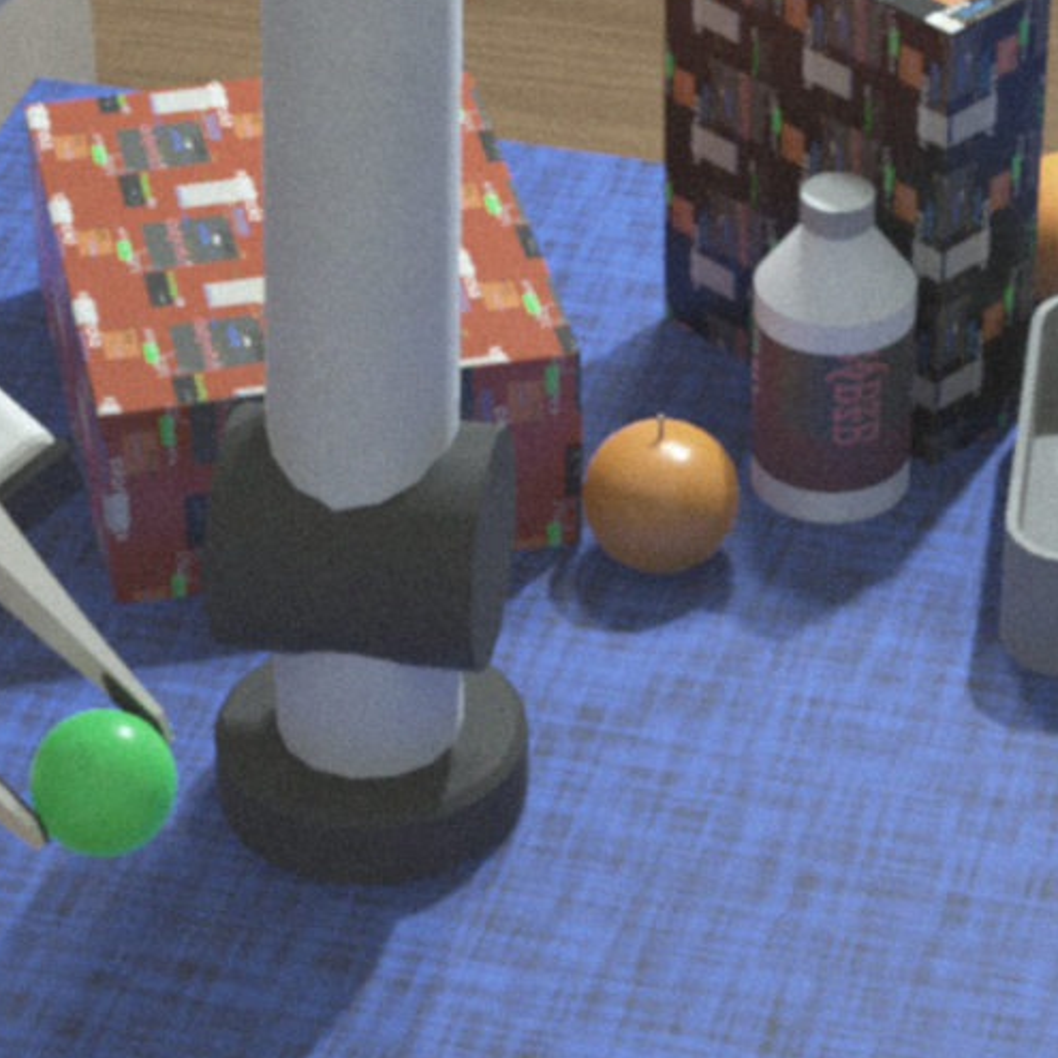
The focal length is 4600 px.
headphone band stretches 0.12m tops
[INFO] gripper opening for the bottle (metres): 0.07
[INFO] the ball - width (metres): 0.04
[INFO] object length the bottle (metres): 0.15
